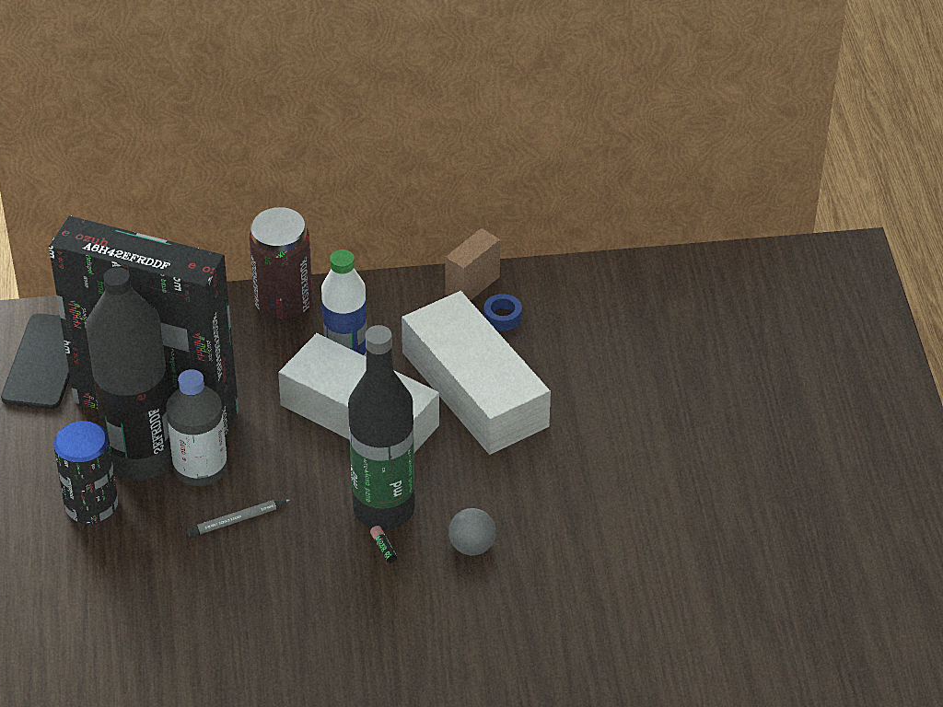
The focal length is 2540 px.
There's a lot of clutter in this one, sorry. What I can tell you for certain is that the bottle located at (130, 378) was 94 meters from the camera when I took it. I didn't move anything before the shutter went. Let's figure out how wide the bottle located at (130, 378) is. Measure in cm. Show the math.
94 meters can't be right, so I'll go by the picture.
Depth: about 303.2 cm
Opposite edges: (94, 378), (165, 368)
Apparent size = sqrt((165 - 94)^2 + (378 - 368)^2) = 72 px
Actual size = depth * apparent size / focal length = 303.2 * 72 / 2540 = 8.6 cm
